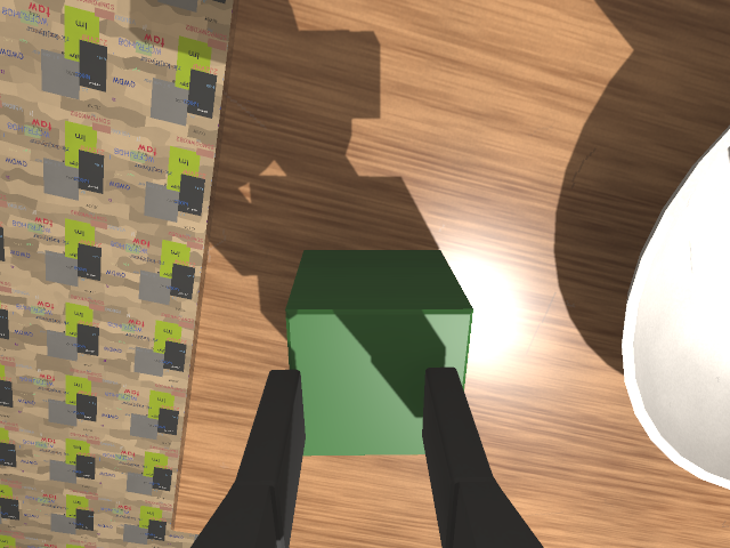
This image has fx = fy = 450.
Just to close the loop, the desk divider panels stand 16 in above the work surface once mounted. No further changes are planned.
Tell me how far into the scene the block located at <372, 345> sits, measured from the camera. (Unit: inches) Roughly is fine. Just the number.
4

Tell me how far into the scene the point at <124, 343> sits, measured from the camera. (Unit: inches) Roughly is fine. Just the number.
36

